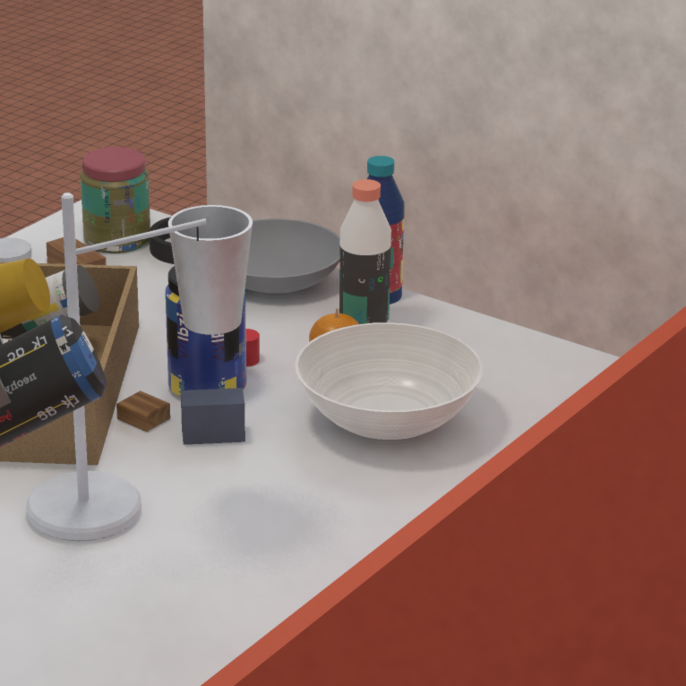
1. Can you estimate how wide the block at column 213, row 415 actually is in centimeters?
Somewhere near 6 cm.
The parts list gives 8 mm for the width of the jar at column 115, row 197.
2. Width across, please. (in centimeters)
8 mm can't be right. It looks like about 8 cm.
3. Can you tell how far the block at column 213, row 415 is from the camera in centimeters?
About 212 cm.
